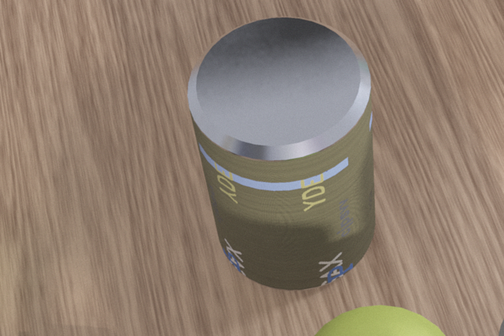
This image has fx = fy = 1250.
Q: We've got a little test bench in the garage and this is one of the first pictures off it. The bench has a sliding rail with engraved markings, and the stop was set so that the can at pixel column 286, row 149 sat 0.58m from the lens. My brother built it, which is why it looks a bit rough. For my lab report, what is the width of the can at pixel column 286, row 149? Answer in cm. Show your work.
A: Depth ≈ 58.0 cm (as stated)
Opposite edges: (200, 156), (372, 150)
Size in the image = √((372 - 200)² + (156 - 150)²) = 172 px
Actual size = depth · size in the image / focal length = 58.0 · 172 / 1250 = 8.0 cm
